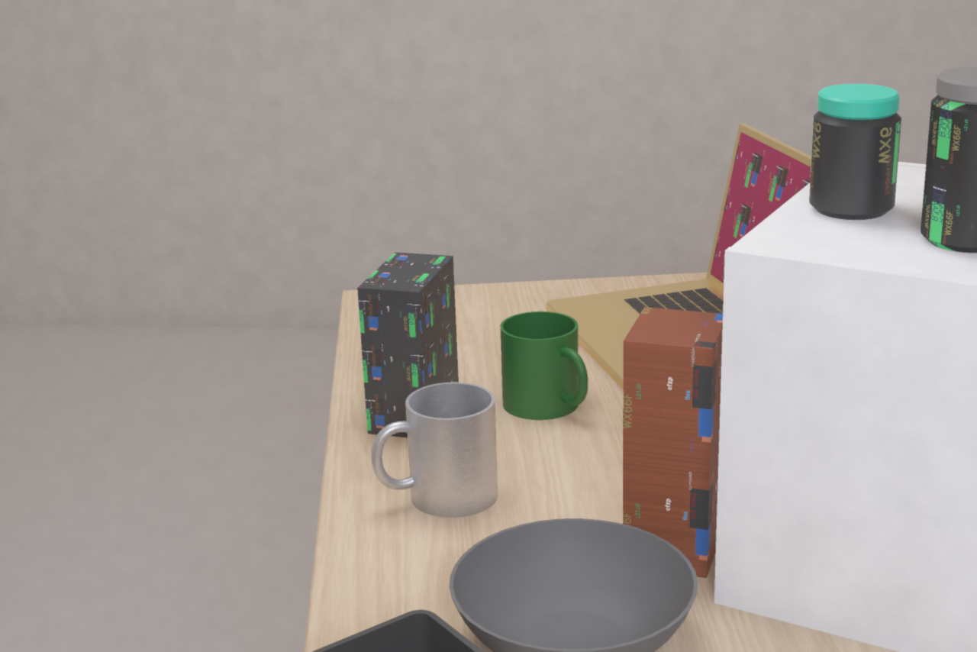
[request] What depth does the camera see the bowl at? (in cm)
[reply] 116.6 cm
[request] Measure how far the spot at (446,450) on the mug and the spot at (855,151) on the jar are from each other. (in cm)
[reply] 44.4 cm
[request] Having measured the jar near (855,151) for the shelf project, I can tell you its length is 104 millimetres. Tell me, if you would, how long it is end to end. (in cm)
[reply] 10.4 cm
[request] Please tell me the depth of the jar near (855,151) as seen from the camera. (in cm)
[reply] 108 cm
